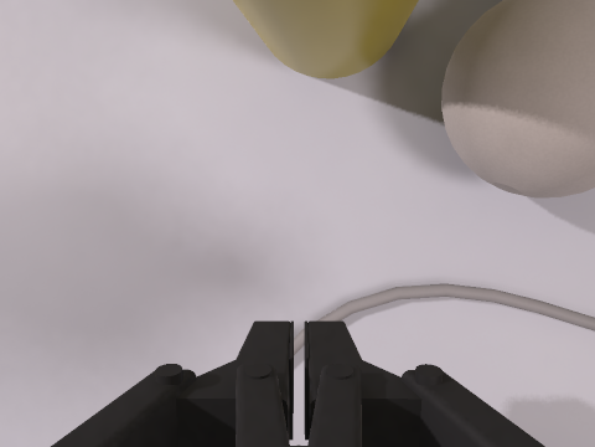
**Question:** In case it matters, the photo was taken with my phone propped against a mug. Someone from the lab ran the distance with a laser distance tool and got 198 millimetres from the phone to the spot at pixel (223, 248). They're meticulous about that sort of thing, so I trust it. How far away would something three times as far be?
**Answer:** That would be 594 millimetres.

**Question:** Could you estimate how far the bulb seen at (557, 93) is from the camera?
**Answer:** That's 132 millimetres.

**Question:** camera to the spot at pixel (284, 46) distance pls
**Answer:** That's 162 millimetres.

